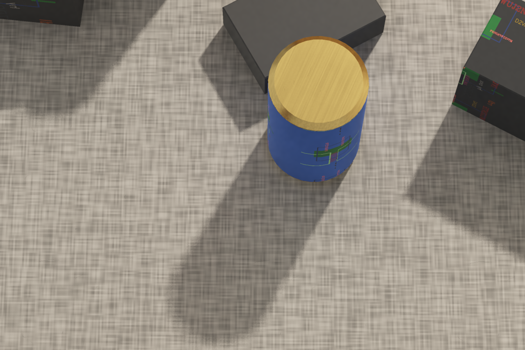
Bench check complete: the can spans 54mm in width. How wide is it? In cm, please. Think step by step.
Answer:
True size = 5.4 cm, as given
There's nothing to calculate: the width is 5.4 cm.
